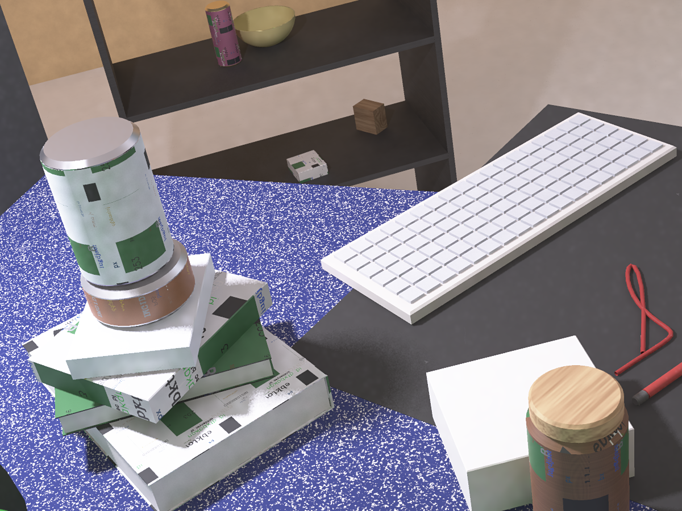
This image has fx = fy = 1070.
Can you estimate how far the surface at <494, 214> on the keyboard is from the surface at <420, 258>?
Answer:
9.4 cm
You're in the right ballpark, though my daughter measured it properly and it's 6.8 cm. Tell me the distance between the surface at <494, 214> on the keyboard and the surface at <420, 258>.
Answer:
6.8 cm
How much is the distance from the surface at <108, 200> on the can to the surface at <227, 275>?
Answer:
11.8 cm
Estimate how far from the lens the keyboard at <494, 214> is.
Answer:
74 cm
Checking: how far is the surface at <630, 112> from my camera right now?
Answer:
222.4 cm
